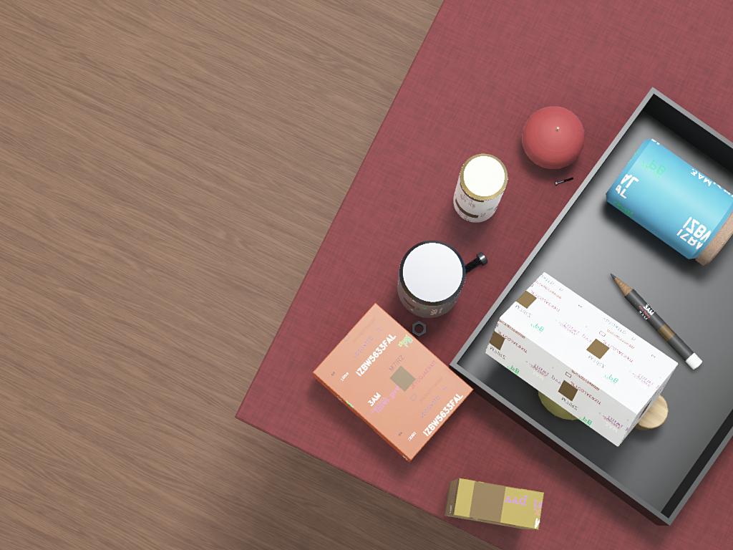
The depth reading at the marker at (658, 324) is 1.7 m.
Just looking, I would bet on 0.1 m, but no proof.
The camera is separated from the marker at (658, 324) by 1.7 m.
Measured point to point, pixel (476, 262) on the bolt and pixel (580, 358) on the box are 0.2 m apart.
